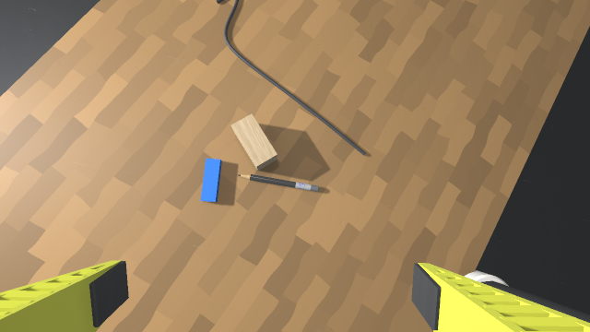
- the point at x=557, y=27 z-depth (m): 0.49
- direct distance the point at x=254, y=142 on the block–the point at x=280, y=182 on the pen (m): 0.07
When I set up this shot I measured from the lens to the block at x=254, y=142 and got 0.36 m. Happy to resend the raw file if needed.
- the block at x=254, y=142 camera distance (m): 0.36
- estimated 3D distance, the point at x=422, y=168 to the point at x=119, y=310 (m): 0.51
